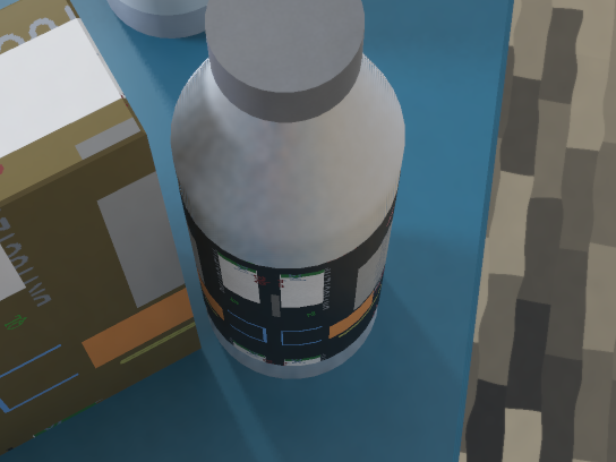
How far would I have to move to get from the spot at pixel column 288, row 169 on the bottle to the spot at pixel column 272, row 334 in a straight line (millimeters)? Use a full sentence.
A straight line from the spot at pixel column 288, row 169 on the bottle to the spot at pixel column 272, row 334 would be 92 mm long.
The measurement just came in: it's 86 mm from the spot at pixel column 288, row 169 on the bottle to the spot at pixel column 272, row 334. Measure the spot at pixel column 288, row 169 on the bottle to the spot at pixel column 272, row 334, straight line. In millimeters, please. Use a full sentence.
In the real scene, the spot at pixel column 288, row 169 on the bottle and the spot at pixel column 272, row 334 are separated by 86 mm, point to point.
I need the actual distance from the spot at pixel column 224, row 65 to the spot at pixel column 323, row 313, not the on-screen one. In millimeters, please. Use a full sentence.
A straight line from the spot at pixel column 224, row 65 to the spot at pixel column 323, row 313 would be 101 mm long.
